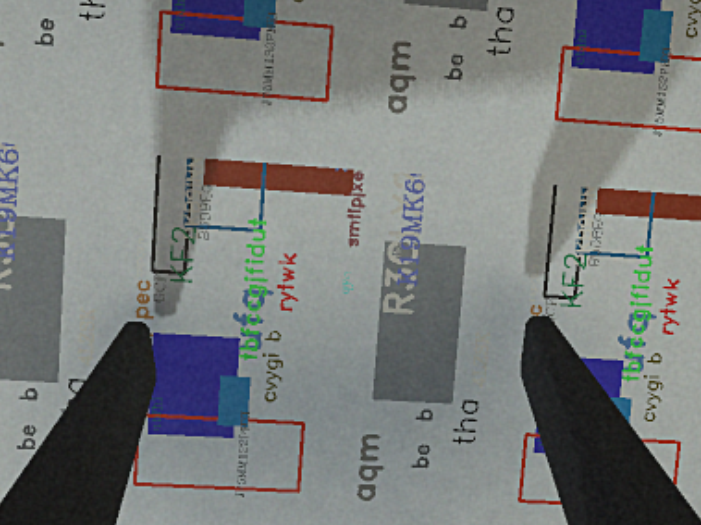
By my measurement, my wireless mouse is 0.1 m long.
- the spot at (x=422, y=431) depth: 0.183 m
